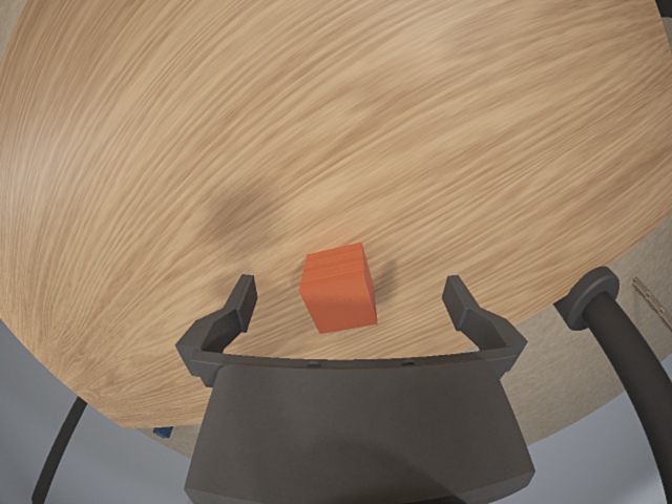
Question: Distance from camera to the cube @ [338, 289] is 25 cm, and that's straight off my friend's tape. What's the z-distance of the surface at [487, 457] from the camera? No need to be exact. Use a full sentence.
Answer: The range from the camera to the surface at [487, 457] is 7 cm.

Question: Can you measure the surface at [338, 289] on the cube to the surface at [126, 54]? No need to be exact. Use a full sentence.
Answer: In the real scene, the surface at [338, 289] on the cube and the surface at [126, 54] are separated by 33 cm, point to point.

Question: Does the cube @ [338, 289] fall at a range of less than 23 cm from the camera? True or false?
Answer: False

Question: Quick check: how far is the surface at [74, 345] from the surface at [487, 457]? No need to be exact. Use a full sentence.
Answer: The vector from the surface at [74, 345] to the surface at [487, 457] has a length of 88 cm.

